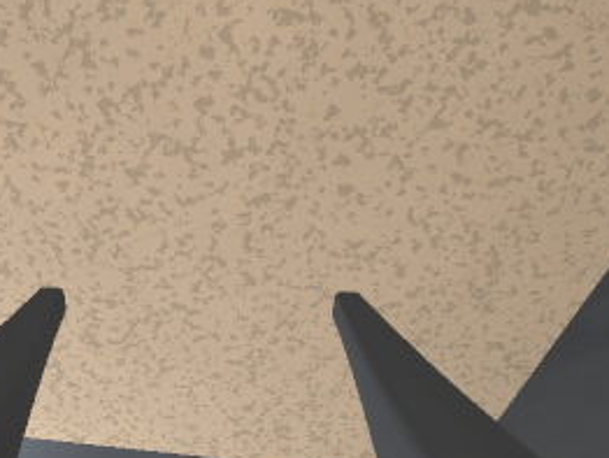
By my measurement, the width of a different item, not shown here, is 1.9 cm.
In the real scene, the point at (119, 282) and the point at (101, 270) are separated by 0.9 cm, point to point.
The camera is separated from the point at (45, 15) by 11.3 cm.
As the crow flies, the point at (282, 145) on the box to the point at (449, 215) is 6.6 cm.
